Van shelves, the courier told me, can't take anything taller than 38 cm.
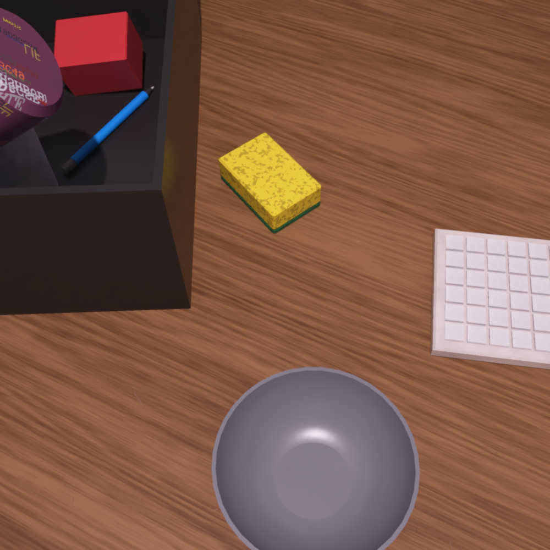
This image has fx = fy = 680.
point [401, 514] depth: 48 cm.
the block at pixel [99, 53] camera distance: 72 cm.
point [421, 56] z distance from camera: 80 cm.
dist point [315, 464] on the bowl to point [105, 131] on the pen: 42 cm.
